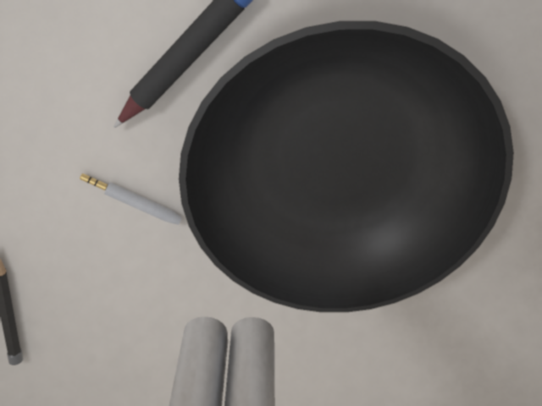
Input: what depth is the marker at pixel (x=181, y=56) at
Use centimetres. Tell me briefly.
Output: The depth is 21.3 cm.
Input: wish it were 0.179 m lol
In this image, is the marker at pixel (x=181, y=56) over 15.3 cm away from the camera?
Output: yes
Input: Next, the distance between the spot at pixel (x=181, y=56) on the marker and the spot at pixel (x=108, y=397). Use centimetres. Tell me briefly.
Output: Looks like 25.1 cm.
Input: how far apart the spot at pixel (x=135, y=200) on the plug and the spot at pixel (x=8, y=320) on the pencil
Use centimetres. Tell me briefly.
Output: ~12.1 cm
